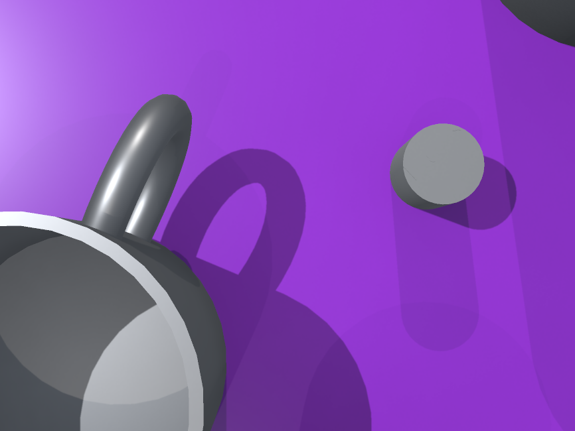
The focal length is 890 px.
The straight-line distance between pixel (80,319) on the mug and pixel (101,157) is 0.05 m.
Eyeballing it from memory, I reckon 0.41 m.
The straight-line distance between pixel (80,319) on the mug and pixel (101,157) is 0.05 m.
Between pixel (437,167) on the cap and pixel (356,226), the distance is 0.04 m.
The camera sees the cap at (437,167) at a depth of 0.24 m.
